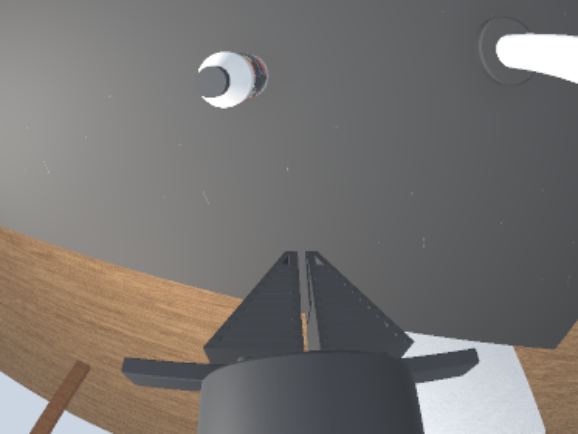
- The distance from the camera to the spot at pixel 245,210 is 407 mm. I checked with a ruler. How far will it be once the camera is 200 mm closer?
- 207 mm
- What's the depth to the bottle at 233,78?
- 247 mm
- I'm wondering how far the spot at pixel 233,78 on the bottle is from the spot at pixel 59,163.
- 350 mm
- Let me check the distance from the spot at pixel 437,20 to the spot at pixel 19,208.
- 715 mm
